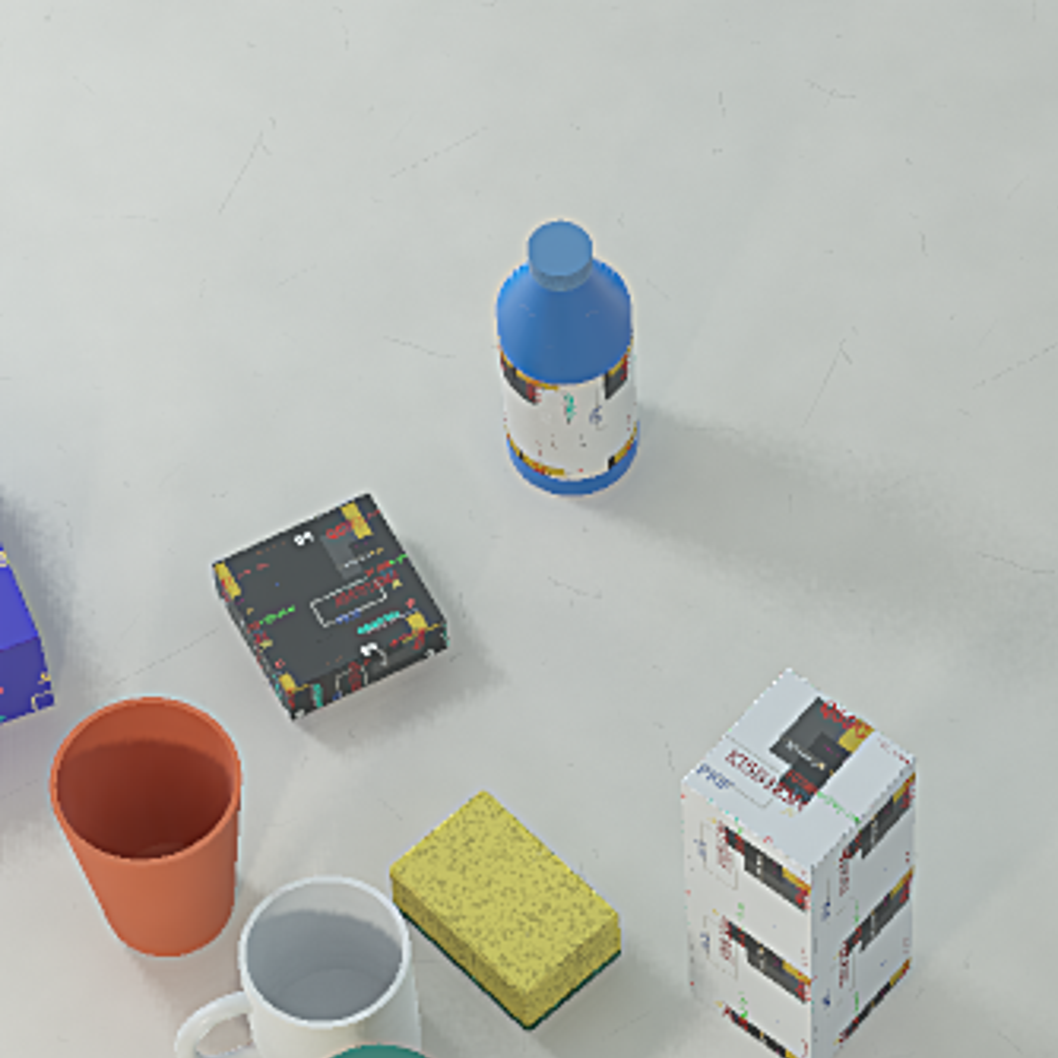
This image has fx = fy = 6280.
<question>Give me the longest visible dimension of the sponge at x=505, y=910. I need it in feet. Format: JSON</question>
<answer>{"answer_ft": 0.3}</answer>
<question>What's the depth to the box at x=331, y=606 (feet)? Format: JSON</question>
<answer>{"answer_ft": 9.6}</answer>
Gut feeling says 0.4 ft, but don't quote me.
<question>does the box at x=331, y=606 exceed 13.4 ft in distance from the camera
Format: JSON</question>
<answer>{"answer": false}</answer>
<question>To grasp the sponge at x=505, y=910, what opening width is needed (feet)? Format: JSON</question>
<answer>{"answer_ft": 0.2}</answer>
